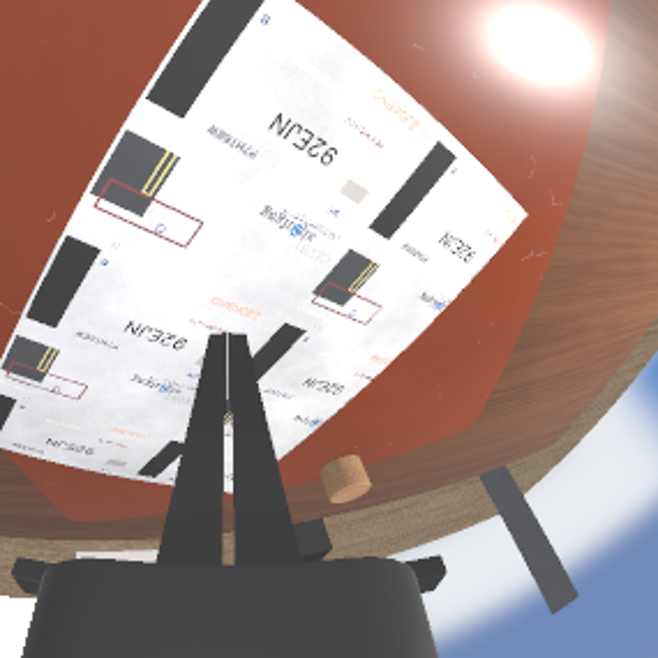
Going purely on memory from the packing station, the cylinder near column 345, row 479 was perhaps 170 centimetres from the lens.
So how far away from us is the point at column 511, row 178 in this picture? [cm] 22.9
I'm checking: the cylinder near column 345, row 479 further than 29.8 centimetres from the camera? Yes
